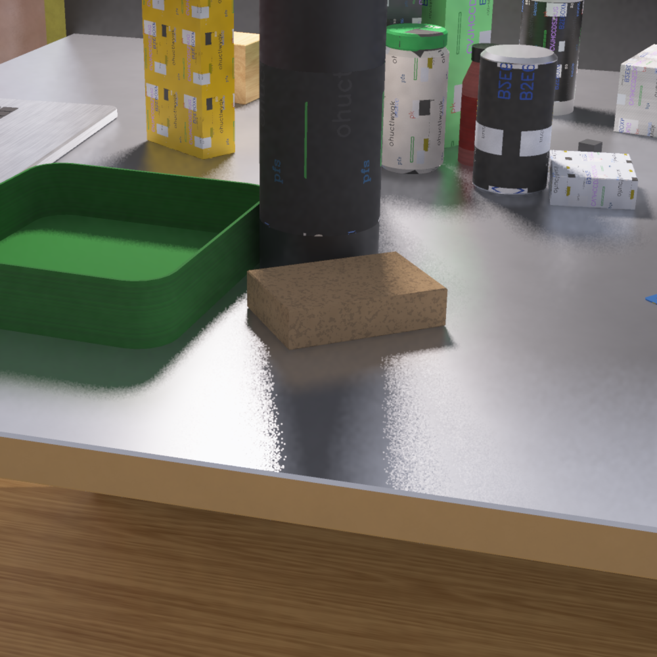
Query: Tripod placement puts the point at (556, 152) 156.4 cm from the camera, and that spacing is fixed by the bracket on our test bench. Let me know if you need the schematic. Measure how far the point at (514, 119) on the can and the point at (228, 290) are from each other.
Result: 44.2 cm.
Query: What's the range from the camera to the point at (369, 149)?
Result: 120 cm.
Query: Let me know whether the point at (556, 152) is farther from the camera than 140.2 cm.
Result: Yes.
